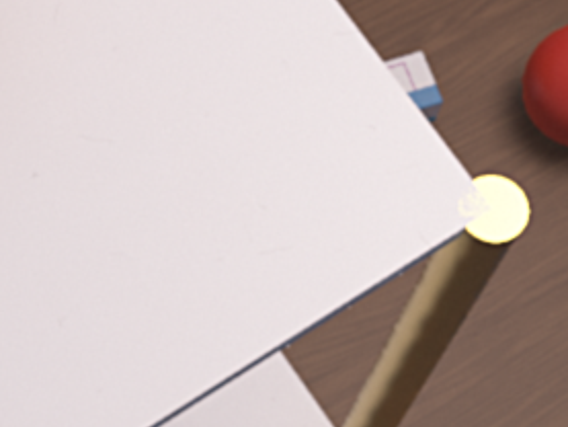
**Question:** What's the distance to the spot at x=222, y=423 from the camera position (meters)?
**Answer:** about 0.85 meters

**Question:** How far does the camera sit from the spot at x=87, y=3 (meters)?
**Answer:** about 0.58 meters

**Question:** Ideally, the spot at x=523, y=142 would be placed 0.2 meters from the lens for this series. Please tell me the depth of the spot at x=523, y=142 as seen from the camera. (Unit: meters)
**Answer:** about 1.27 meters

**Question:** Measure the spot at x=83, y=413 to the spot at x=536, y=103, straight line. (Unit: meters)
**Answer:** about 0.75 meters

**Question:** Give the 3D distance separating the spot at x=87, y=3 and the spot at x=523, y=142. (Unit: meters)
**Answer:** about 0.73 meters

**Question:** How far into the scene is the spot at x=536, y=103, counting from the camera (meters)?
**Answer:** about 1.23 meters

